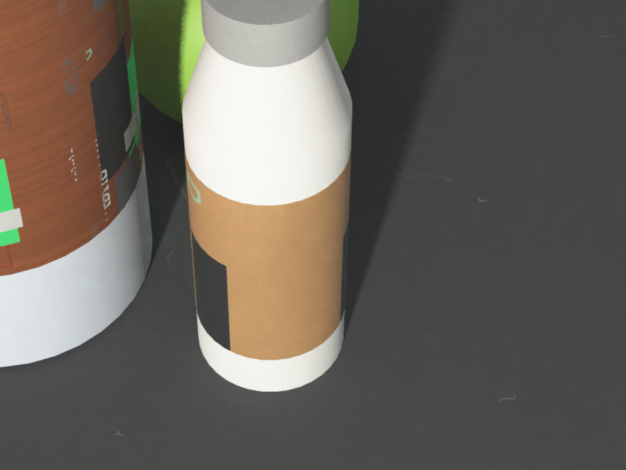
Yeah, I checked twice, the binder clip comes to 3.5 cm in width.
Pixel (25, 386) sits 45.7 cm from the camera.
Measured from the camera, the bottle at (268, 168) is 38.7 cm away.
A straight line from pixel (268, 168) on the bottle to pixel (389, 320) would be 10.1 cm long.
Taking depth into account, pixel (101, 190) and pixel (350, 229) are 9.5 cm apart.
